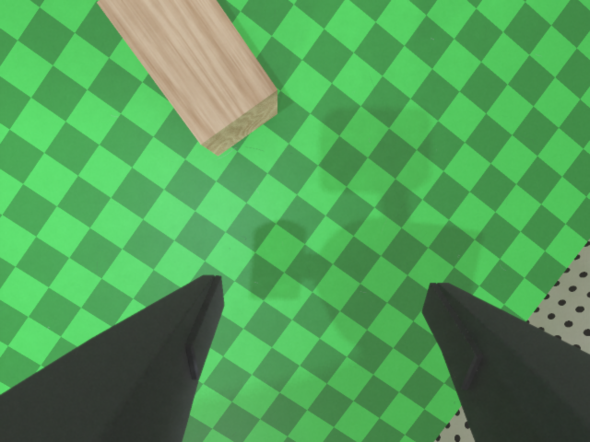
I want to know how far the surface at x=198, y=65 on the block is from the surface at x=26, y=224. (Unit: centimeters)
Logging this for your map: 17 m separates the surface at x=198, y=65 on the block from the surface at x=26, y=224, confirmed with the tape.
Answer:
Roughly 16.7 cm. The 17 m figure must have the wrong number or unit.
